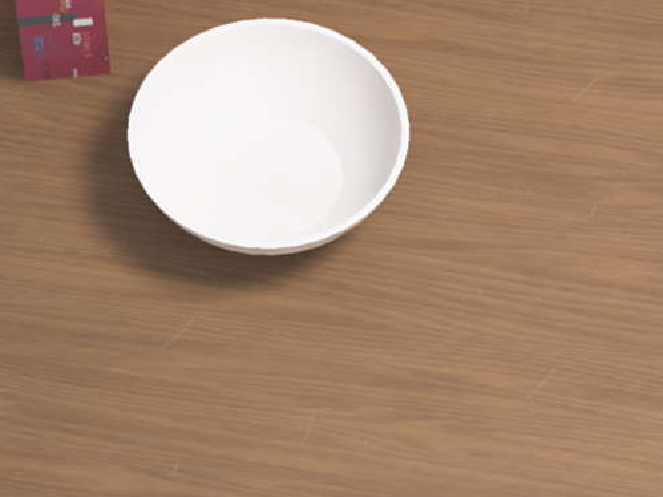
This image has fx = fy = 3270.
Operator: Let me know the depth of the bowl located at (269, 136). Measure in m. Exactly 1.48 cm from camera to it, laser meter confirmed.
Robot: 1.48 cm can't be right. It looks like about 1.48 m.
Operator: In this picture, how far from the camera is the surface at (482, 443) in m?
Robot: 1.39 m
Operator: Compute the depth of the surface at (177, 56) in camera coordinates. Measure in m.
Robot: 1.46 m
